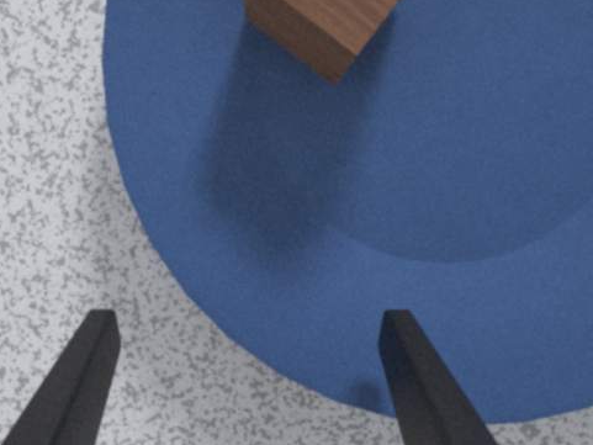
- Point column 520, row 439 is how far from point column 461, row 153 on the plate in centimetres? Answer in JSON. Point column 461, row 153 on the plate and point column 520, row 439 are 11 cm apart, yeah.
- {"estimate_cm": 11}
